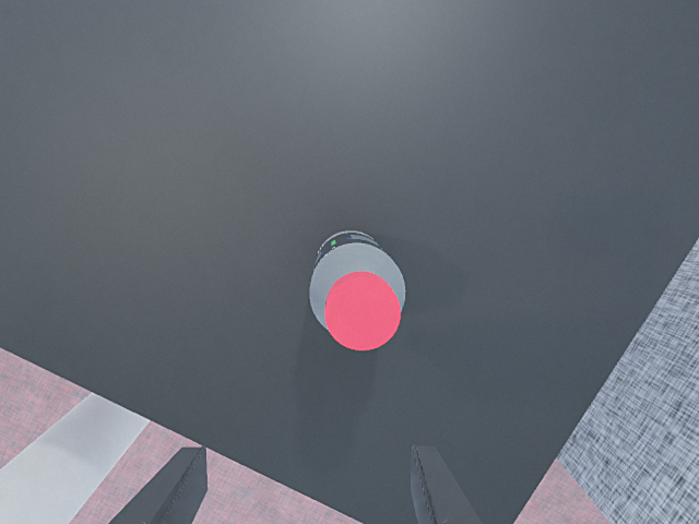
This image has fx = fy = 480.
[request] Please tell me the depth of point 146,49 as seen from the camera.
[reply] approx. 29.2 centimetres
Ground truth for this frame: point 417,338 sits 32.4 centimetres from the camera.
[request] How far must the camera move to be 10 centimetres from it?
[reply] 22.4 centimetres
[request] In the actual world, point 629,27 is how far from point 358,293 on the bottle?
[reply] approx. 25.7 centimetres
